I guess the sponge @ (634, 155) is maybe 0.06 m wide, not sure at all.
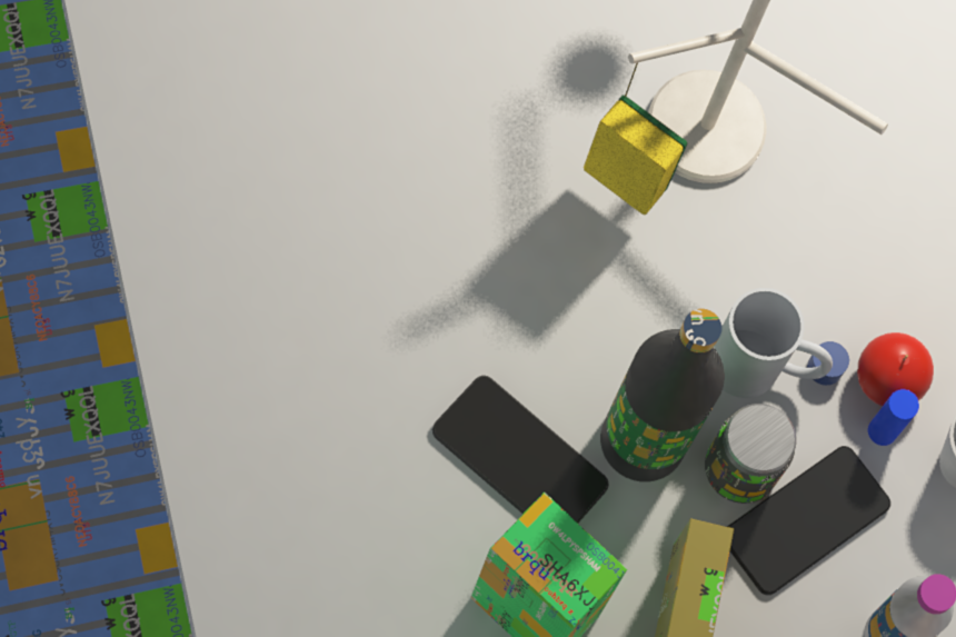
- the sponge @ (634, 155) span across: 0.08 m.
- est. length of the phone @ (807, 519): 0.14 m.
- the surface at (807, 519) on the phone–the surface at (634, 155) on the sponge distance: 0.35 m.
